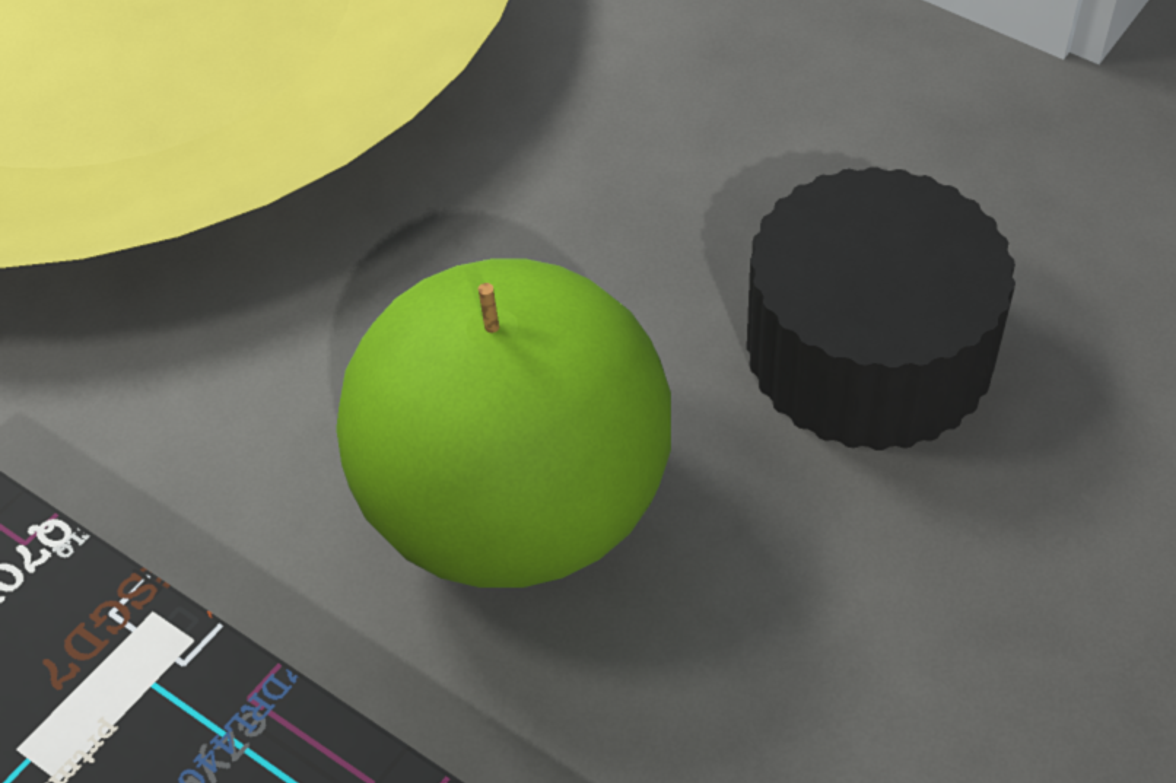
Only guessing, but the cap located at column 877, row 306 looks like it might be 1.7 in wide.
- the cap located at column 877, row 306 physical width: 2 in
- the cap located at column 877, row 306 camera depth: 11.8 in
